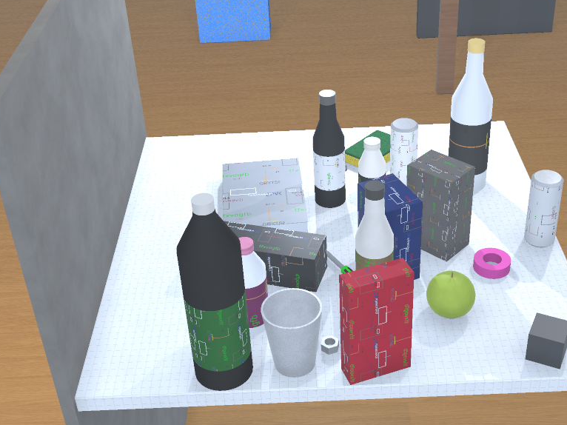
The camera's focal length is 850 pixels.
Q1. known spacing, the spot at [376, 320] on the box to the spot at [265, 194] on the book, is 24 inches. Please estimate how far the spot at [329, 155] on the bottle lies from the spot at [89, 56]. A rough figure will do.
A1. I get 22 inches.

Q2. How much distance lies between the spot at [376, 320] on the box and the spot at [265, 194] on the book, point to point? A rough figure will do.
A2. That's given as 24 inches.

